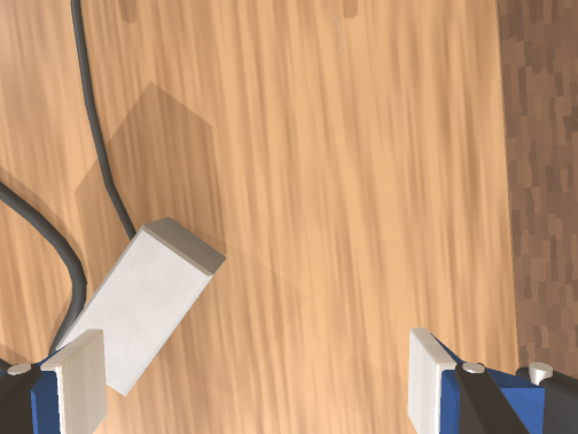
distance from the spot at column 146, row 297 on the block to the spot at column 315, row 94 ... 12 centimeters
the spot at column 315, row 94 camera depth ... 21 centimeters
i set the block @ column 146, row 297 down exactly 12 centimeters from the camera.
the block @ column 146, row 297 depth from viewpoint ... 12 centimeters
